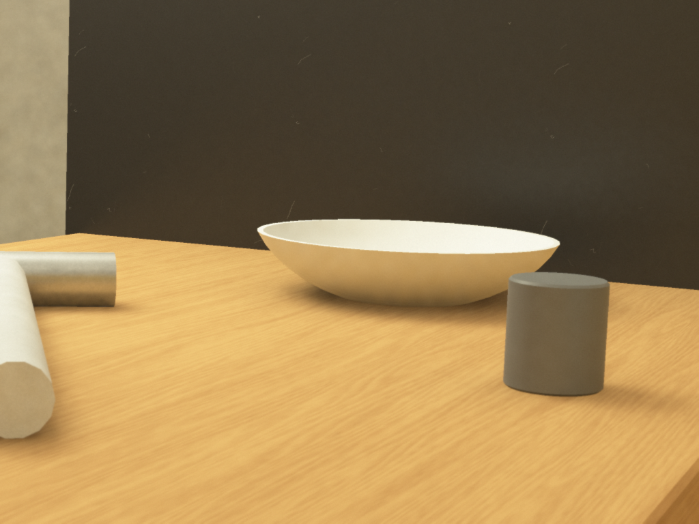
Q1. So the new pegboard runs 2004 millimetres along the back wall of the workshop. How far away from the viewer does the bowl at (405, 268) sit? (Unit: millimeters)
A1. 743 millimetres

